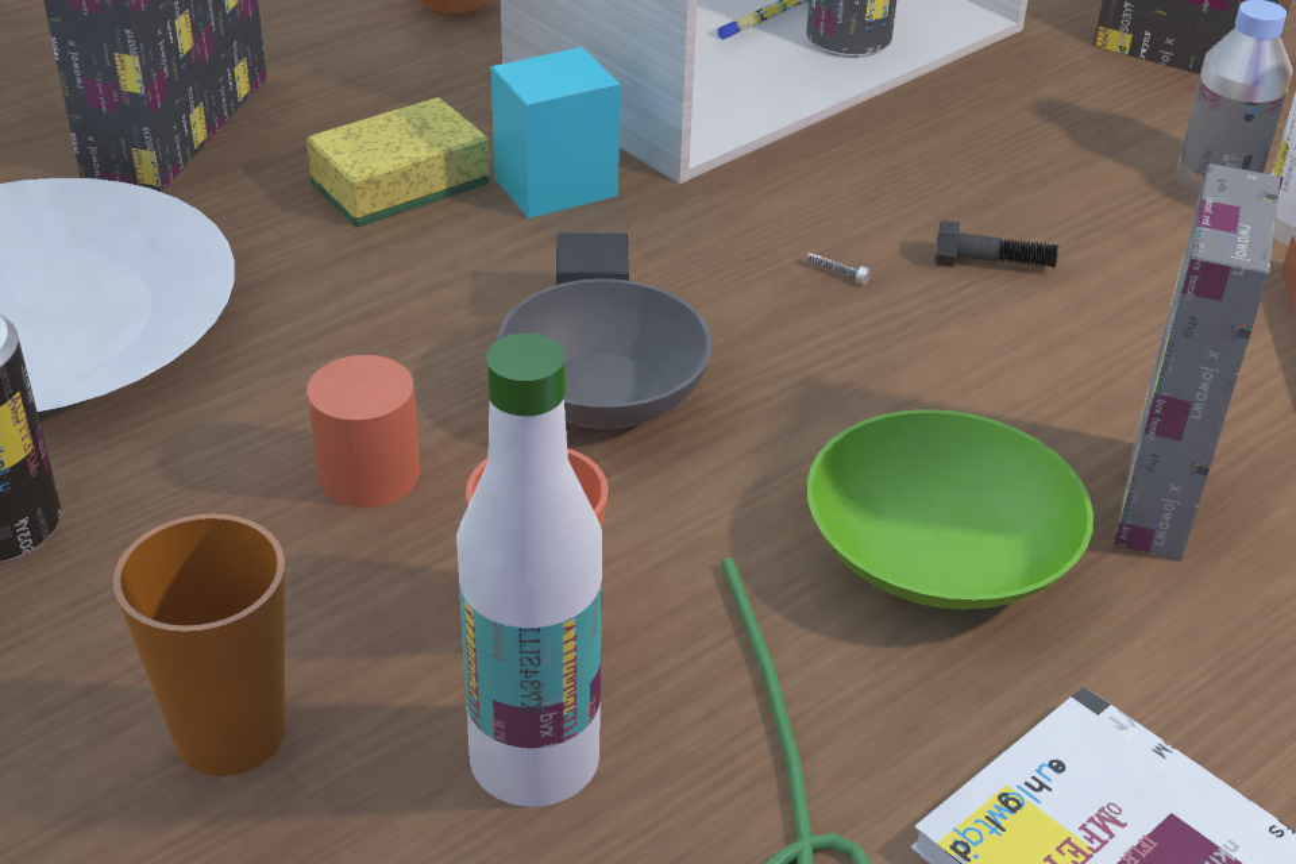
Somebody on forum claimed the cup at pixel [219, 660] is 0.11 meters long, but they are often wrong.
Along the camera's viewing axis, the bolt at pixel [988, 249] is 1.121 meters out.
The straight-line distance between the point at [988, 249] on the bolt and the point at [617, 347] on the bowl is 0.257 meters.
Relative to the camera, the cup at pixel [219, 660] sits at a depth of 0.74 meters.
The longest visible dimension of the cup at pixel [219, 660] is 0.118 meters.
